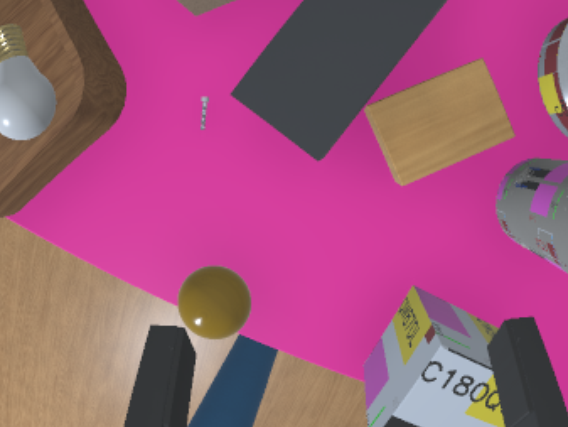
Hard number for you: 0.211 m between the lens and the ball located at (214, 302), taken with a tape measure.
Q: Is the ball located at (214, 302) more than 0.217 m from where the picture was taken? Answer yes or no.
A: No
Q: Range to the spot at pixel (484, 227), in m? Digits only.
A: 0.224
